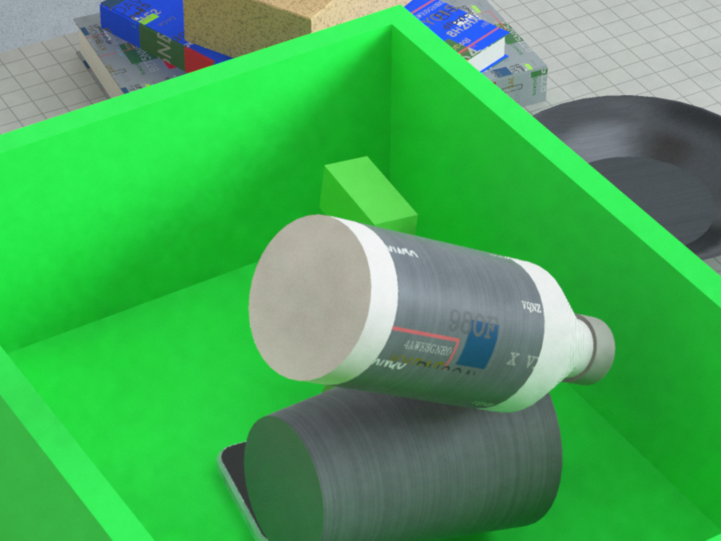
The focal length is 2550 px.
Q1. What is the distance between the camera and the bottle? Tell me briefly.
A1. About 97.4 centimeters from the camera.

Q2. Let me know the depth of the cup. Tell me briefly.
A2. Maybe 105.6 centimeters.

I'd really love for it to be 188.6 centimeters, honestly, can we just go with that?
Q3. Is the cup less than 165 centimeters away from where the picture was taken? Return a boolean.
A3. true

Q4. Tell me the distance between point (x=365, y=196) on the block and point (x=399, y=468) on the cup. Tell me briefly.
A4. Somewhere around 18 centimeters.

